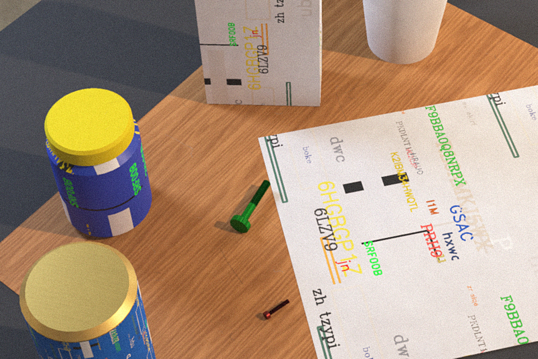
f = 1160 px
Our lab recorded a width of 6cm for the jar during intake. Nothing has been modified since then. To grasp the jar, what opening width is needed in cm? 6
